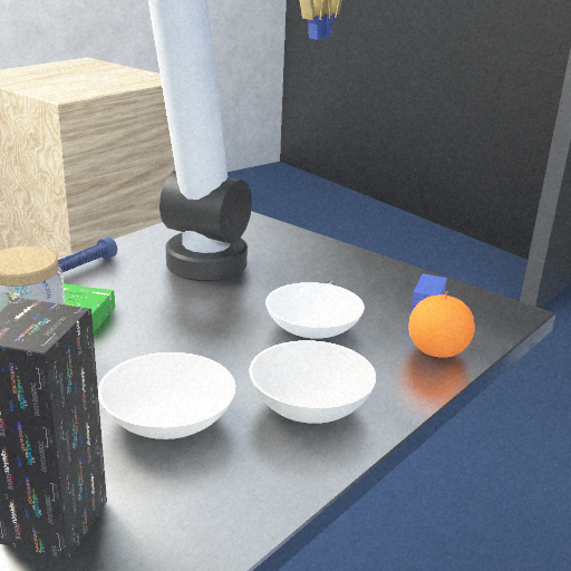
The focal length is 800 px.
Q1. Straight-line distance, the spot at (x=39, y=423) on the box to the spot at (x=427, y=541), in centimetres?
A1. 145.7

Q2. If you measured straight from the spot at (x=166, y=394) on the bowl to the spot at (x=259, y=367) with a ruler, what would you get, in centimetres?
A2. 10.5

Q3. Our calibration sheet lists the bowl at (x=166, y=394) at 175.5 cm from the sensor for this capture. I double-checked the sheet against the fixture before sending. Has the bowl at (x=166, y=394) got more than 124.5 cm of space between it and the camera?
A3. Yes.

